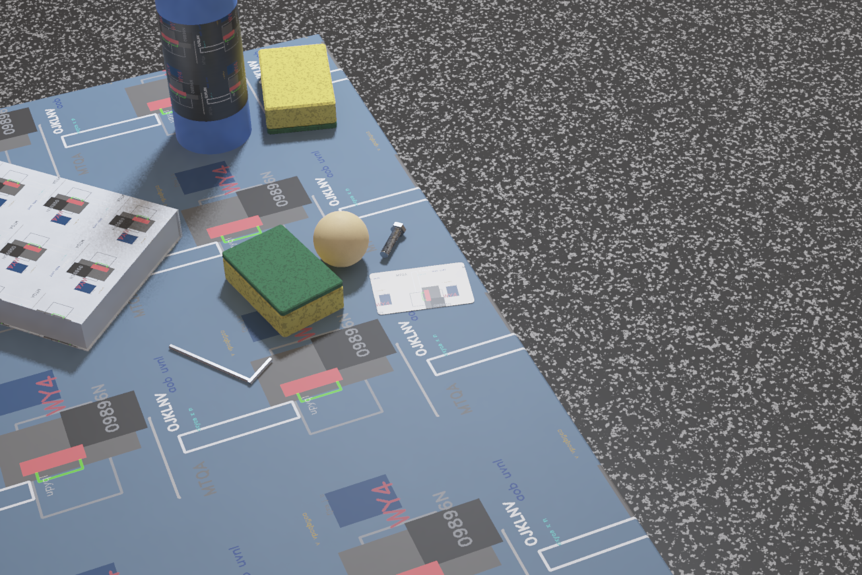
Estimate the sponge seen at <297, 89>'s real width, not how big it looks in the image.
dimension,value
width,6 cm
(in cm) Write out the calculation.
True size = 6.0 cm (your figure)
Answer: 6.0 cm
